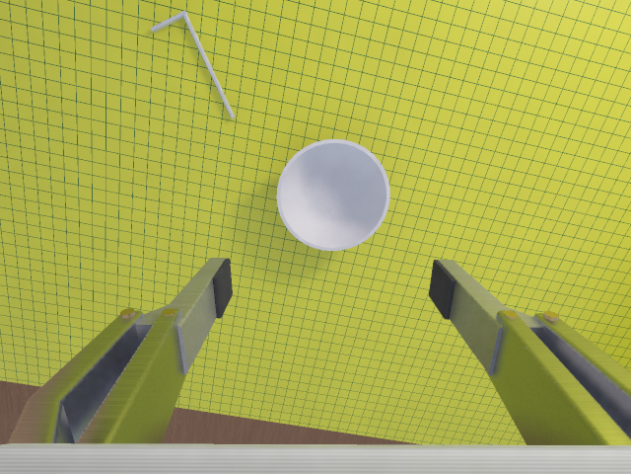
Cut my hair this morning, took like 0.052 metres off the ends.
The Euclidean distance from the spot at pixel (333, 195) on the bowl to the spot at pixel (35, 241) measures 0.29 metres.
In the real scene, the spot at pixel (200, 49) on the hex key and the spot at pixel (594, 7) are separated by 0.312 metres, point to point.
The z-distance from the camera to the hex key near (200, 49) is 0.259 metres.
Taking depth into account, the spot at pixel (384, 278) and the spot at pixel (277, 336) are 0.13 metres apart.
